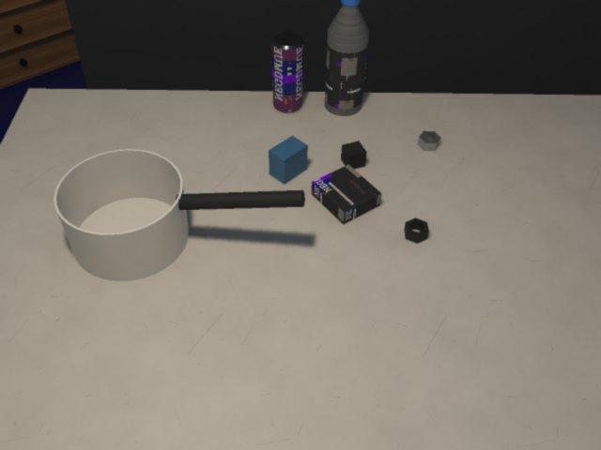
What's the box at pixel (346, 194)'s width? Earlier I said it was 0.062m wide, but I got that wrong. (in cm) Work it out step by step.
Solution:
Depth ≈ 100.2 cm
Edges: (326, 175), (366, 212)
Apparent size = √((366 - 326)² + (212 - 175)²) = 54 px
Focal length ≈ 660 px
Actual size = depth × apparent size / focal length = 100.2 × 54 / 660 = 8.2 cm
